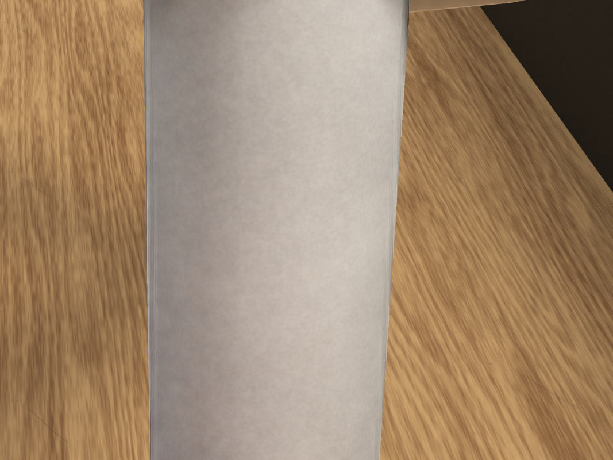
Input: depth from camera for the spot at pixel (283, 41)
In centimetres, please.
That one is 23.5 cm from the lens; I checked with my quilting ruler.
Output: 23.5 cm
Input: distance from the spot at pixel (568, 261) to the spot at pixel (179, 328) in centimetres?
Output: 51.9 cm
